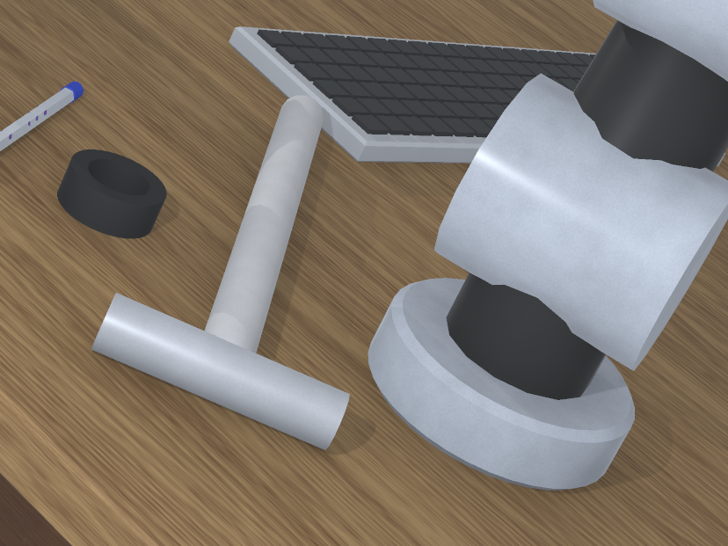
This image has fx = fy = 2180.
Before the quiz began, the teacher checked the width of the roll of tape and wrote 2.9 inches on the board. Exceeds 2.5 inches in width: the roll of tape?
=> Yes
